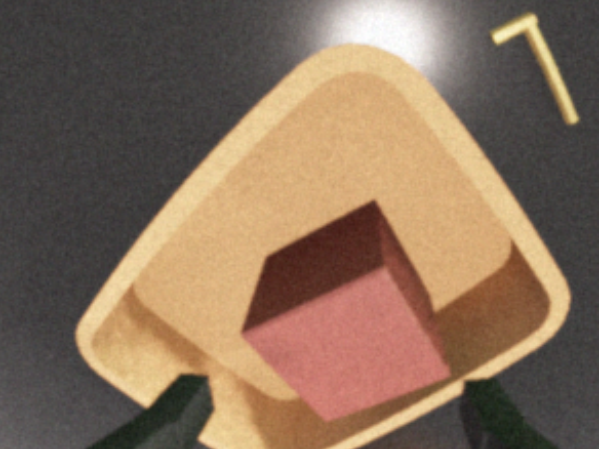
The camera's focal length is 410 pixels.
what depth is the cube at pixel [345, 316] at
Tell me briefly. It's 5 inches away.
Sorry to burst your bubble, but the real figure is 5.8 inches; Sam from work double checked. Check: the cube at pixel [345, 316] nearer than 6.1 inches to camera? yes
